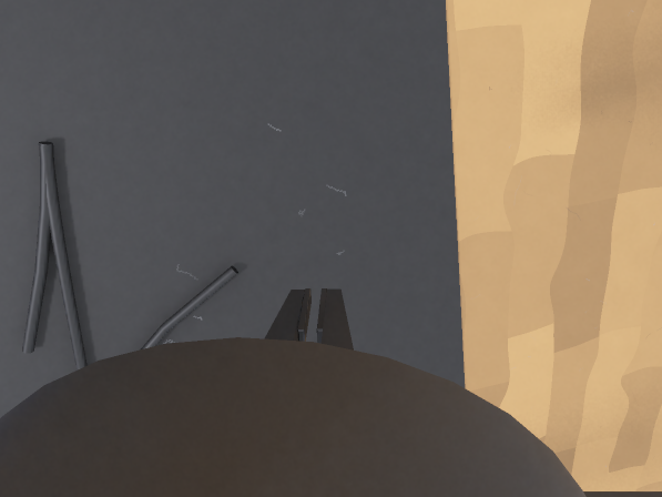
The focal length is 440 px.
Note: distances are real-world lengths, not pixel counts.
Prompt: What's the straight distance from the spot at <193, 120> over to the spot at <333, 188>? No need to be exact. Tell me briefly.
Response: About 7cm.

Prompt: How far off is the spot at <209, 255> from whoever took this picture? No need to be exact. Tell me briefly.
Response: Depth: 22cm.

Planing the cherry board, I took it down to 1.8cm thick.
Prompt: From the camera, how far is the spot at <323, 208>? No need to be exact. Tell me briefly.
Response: It's about 22cm away.

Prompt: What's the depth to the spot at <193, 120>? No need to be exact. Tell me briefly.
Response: Its depth is about 19cm.

